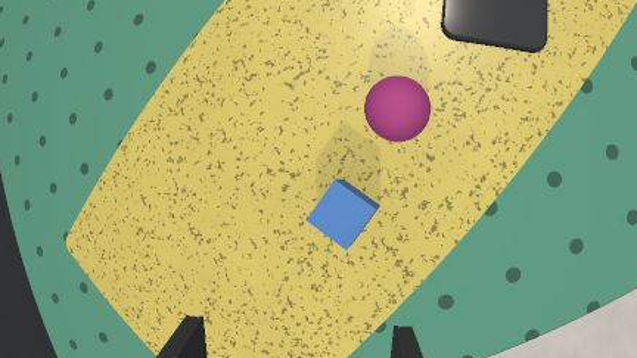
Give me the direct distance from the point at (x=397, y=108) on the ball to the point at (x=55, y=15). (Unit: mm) 349
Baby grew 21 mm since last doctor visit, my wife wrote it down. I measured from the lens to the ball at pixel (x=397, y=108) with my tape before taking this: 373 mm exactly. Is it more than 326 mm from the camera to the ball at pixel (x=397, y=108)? yes
